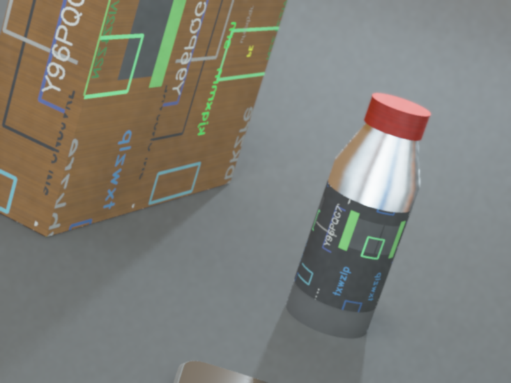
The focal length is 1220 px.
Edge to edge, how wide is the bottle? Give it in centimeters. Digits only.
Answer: 4.3
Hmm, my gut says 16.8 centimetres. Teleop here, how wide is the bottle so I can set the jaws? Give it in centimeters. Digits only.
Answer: 4.3
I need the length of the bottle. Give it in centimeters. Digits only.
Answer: 12.3
